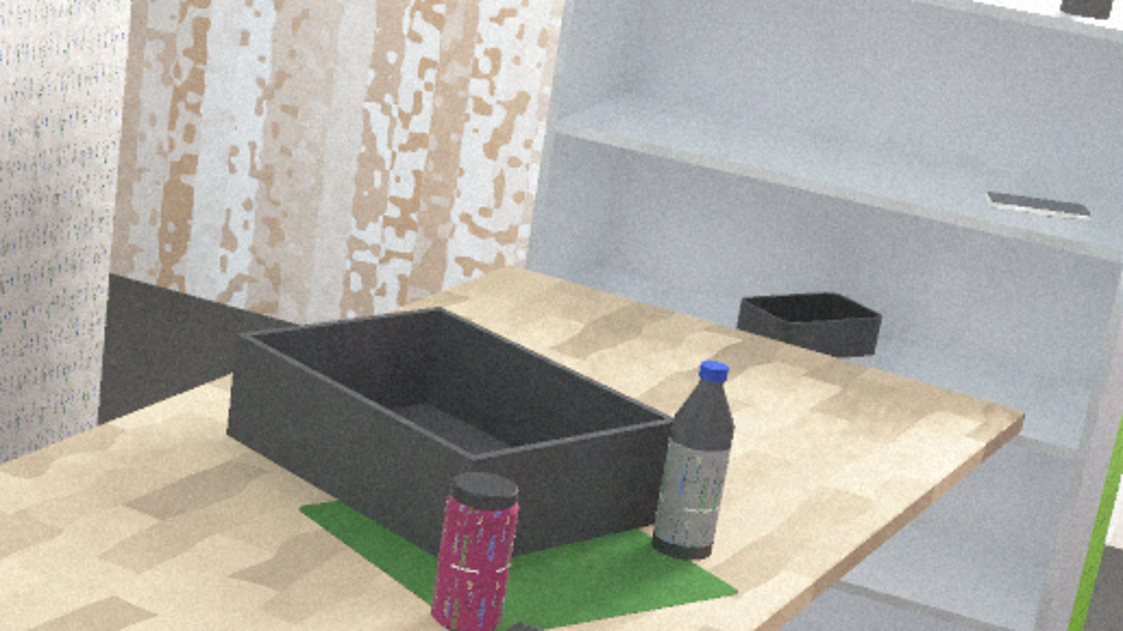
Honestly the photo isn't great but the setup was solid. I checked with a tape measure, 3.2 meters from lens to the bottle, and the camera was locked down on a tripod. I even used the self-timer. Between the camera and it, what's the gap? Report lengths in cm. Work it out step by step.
Depth = 320.0 cm, as given
No estimate is needed, so the answer is 320.0 cm.
